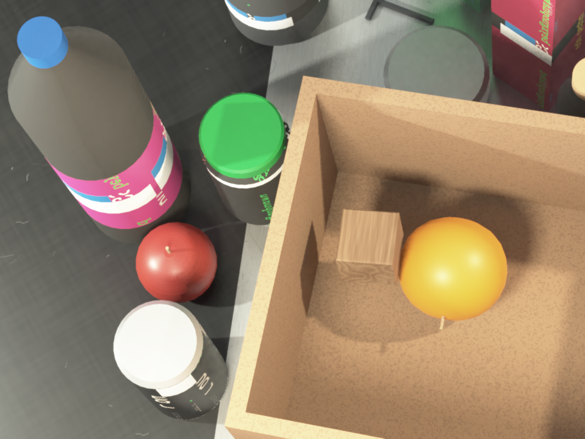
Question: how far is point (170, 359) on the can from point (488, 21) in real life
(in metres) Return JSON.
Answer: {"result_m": 0.409}

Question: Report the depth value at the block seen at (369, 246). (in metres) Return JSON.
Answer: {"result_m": 1.231}

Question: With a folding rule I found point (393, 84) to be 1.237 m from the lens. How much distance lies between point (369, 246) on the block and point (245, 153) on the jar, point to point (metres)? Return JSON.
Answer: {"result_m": 0.107}

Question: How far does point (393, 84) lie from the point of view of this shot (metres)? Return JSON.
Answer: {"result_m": 1.237}

